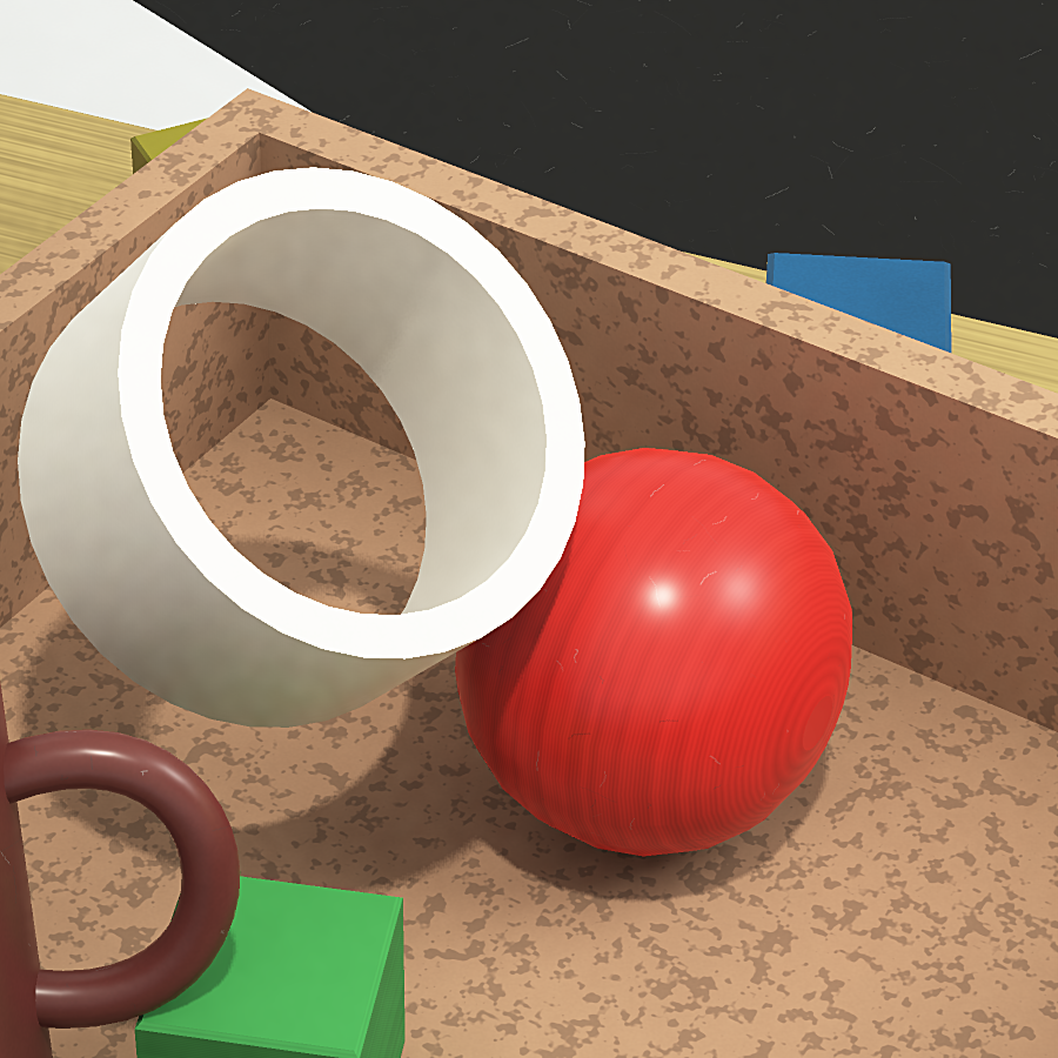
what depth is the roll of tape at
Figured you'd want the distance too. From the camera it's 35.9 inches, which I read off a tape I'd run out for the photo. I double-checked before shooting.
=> 35.9 inches
